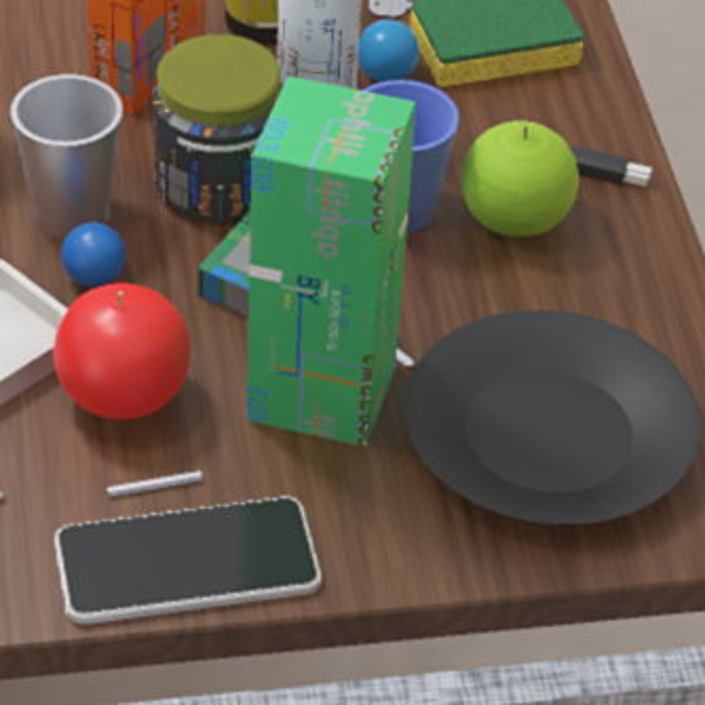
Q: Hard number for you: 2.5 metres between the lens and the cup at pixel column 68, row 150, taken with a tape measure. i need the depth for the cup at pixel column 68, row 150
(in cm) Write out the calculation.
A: Distance = 250.0 cm, as given
So the depth is 250.0 cm.
